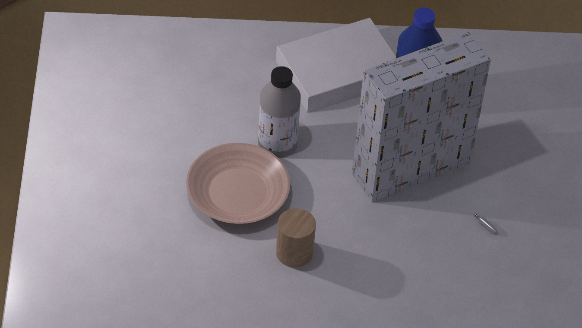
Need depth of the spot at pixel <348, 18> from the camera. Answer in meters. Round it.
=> The depth is 3.8 meters.
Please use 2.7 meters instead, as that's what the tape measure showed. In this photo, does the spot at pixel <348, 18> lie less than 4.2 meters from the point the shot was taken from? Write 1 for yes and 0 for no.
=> 1
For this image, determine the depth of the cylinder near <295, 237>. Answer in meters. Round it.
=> The camera is 1.7 meters from the cylinder near <295, 237>.
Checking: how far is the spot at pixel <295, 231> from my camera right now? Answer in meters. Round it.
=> Depth: 1.7 meters.
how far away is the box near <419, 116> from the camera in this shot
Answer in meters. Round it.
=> The camera is 1.8 meters from the box near <419, 116>.
